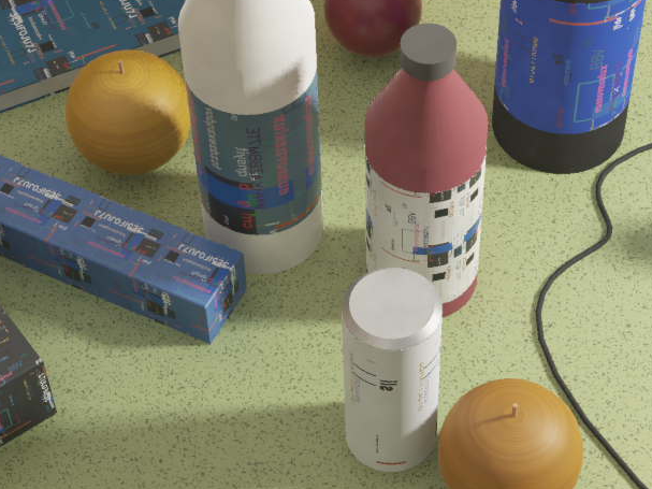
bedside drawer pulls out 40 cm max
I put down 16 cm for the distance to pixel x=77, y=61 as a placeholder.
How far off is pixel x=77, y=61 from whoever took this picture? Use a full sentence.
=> In camera coordinates, pixel x=77, y=61 has a depth of 120.9 cm.
